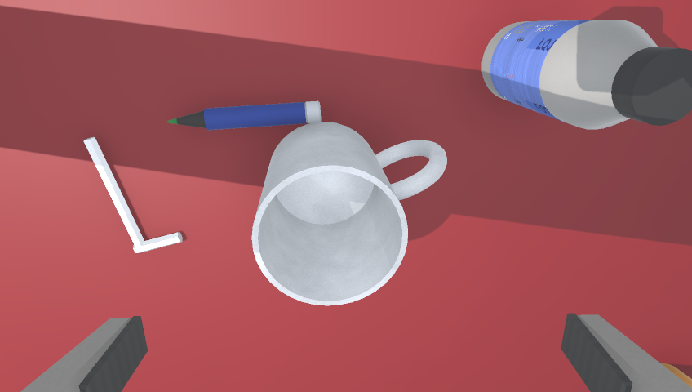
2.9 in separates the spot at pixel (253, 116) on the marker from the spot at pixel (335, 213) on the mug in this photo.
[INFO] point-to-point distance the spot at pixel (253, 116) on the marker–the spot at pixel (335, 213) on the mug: 2.9 in
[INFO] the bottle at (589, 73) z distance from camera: 6.1 in
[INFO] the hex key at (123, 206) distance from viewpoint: 9.5 in
